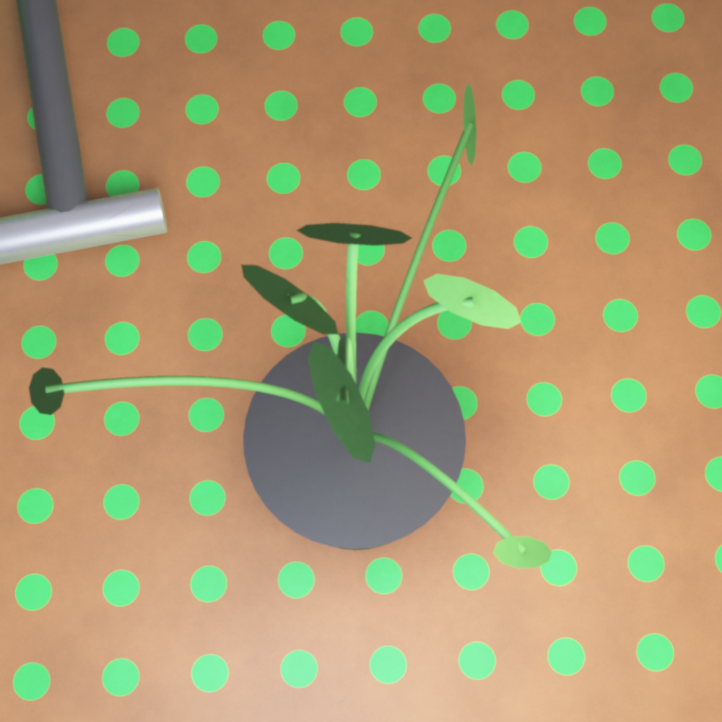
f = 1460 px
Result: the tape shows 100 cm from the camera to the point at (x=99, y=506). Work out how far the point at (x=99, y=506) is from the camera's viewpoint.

100 cm

